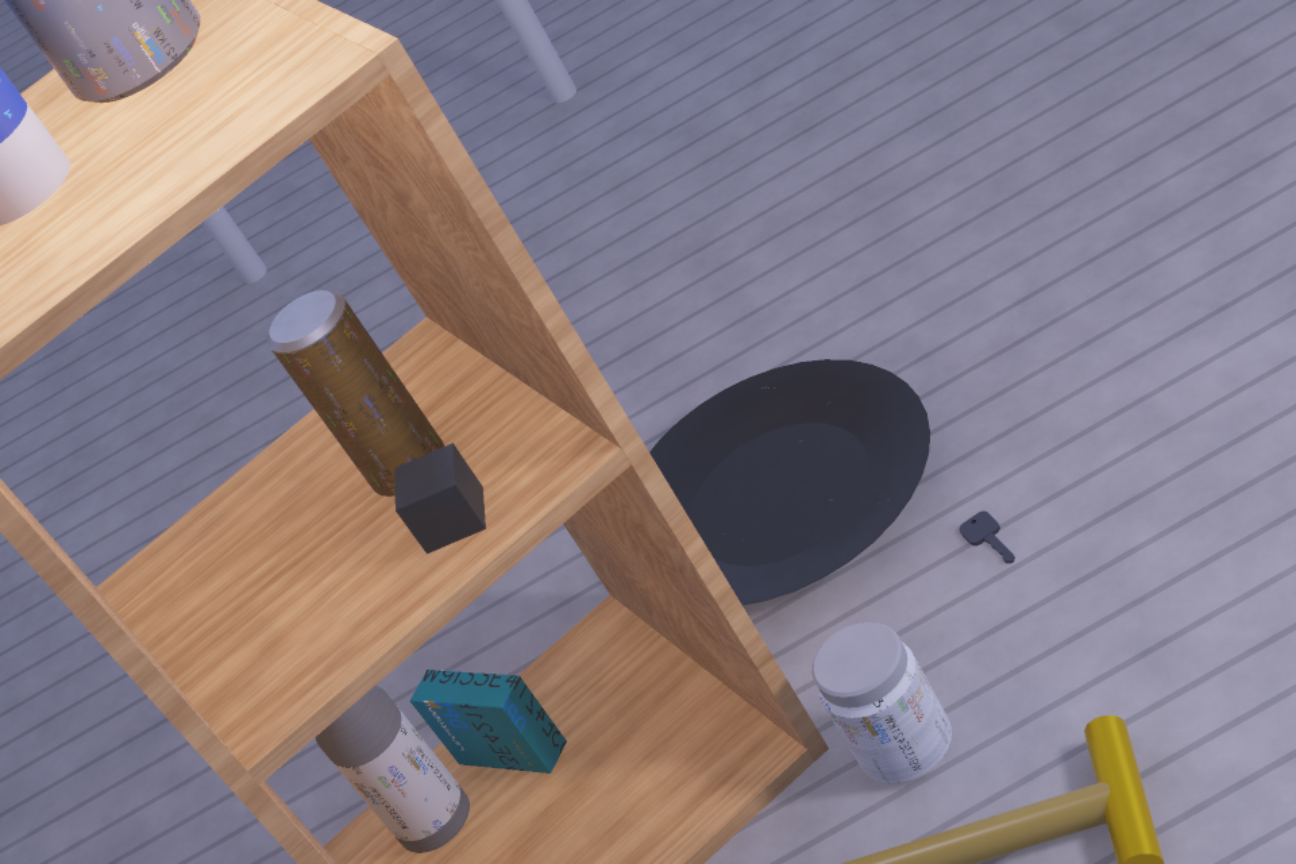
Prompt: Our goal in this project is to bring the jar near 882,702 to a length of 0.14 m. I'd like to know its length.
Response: 0.11 m

